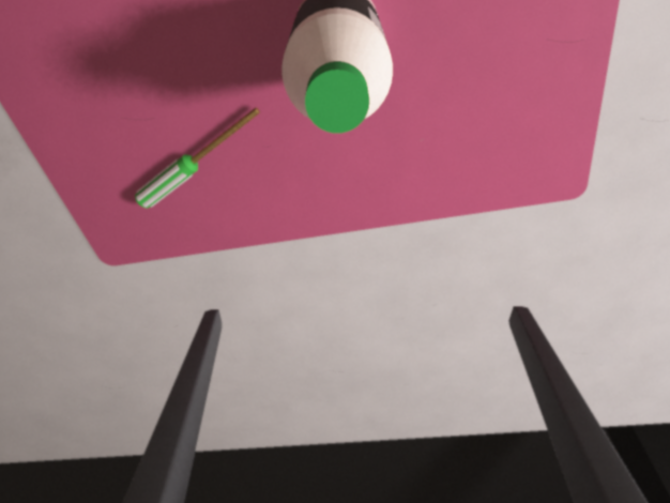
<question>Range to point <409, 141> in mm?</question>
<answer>374 millimetres</answer>
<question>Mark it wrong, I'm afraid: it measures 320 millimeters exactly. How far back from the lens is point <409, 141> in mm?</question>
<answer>320 millimetres</answer>
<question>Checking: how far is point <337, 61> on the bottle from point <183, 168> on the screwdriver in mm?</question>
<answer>169 millimetres</answer>
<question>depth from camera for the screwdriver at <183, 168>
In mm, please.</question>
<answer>317 millimetres</answer>
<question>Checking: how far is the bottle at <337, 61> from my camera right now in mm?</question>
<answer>186 millimetres</answer>
